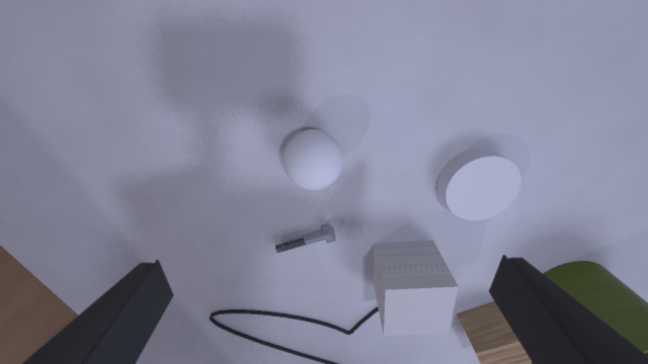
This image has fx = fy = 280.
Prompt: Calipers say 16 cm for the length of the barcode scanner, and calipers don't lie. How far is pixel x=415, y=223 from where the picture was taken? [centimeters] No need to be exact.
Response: 25 cm.

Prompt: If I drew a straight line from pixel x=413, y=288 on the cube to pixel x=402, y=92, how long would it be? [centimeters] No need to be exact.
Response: 14 cm.

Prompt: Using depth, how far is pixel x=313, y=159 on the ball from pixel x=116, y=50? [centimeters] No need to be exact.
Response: 15 cm.

